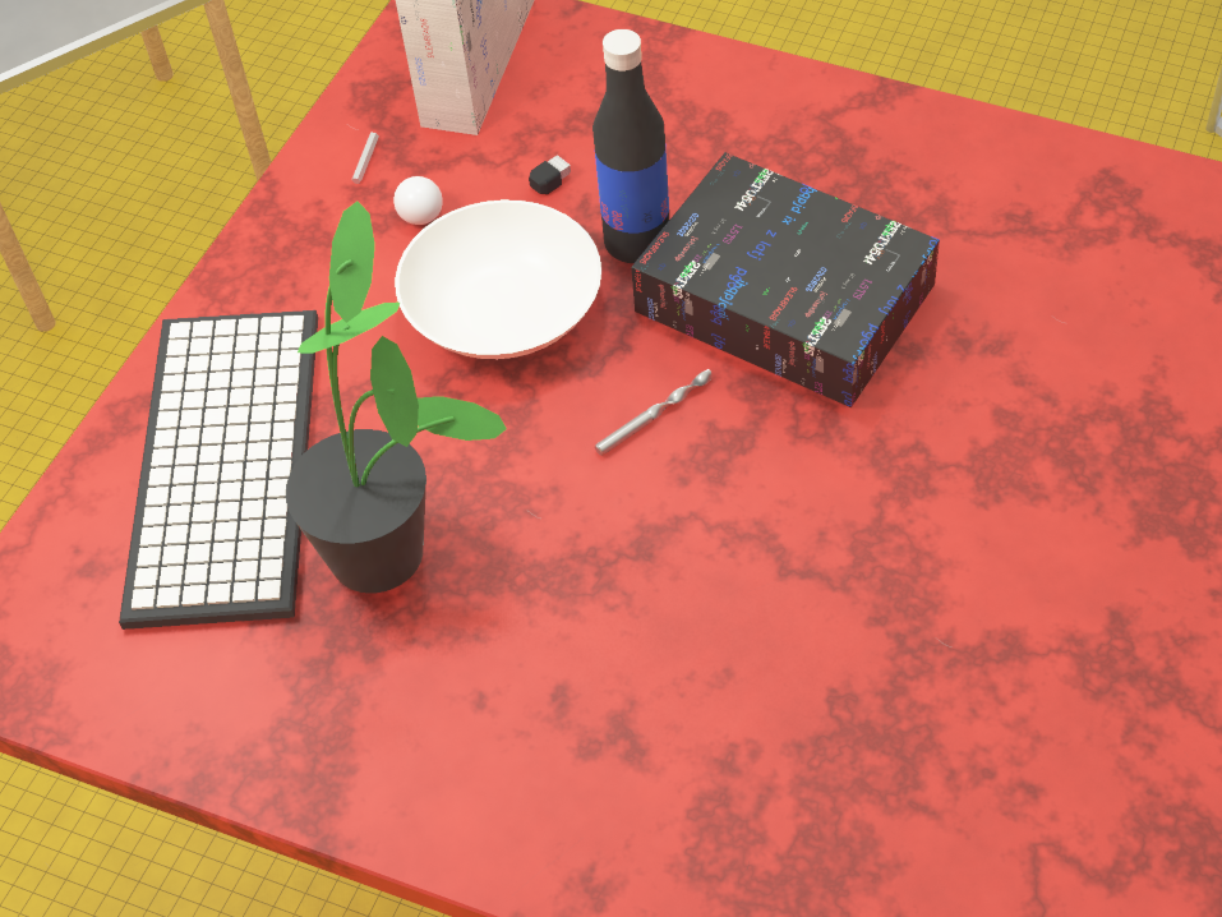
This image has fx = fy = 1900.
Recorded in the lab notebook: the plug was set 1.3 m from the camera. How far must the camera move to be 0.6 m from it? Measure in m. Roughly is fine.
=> 0.7 m.
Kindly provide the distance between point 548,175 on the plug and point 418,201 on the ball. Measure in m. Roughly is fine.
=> 0.1 m.
